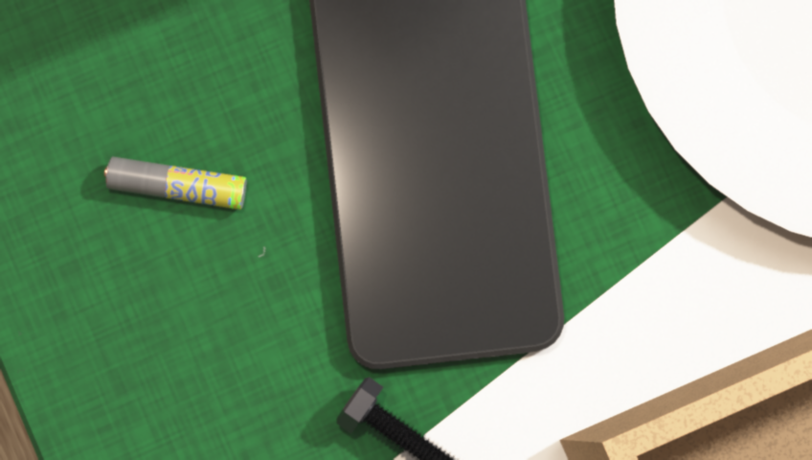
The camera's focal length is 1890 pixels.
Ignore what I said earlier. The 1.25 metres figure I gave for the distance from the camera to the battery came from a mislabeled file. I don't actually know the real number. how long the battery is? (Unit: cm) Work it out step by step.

Depth ≈ 60.5 cm
Edge pixels: (104, 171), (244, 193)
Size in the image = √((244 − 104)² + (193 − 171)²) = 142 px
Real size = depth × size in the image / focal length = 60.5 × 142 / 1890 = 4.5 cm
